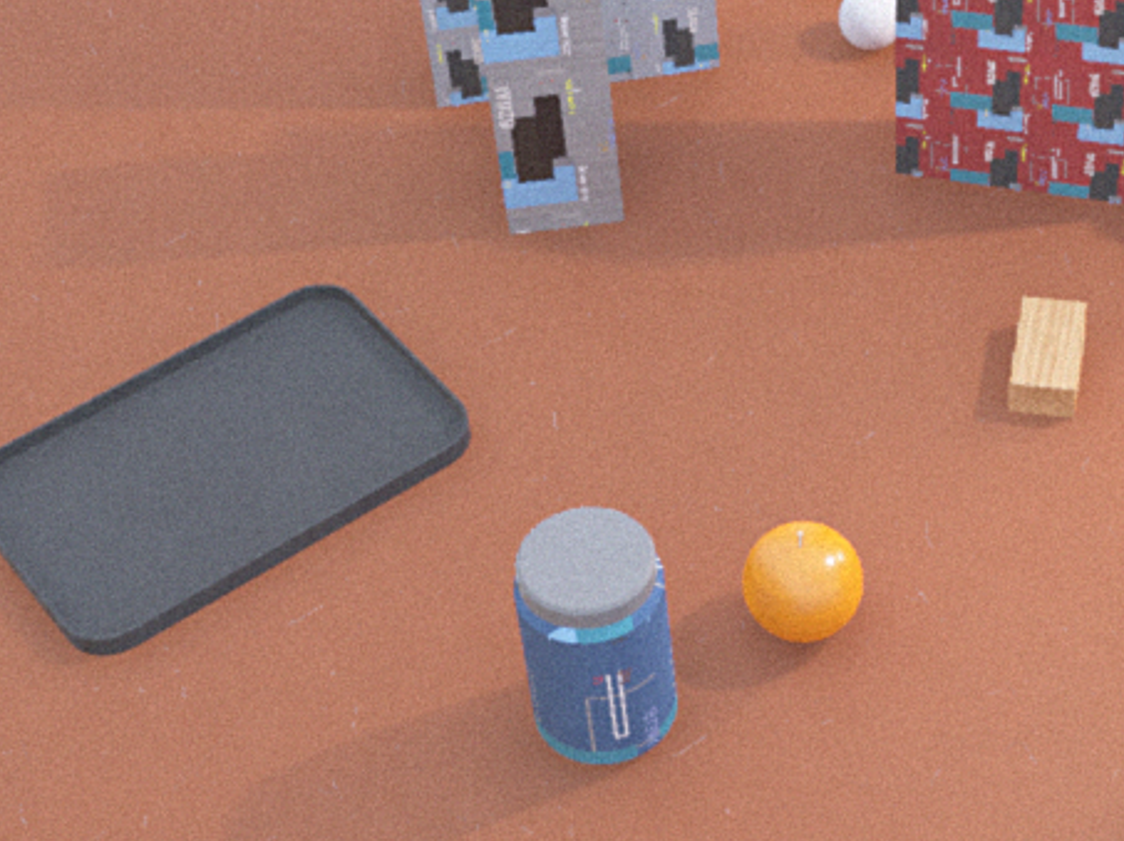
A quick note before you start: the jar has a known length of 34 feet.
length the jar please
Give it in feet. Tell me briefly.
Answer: Roughly 0.4 feet. The 34 feet figure must have the wrong number or unit.
